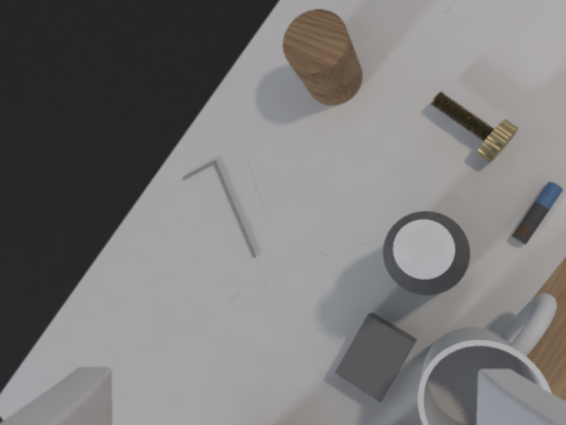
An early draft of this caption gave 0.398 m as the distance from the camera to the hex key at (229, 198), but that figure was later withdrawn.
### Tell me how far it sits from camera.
0.445 m

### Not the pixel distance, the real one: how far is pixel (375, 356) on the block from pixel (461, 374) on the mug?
0.06 m

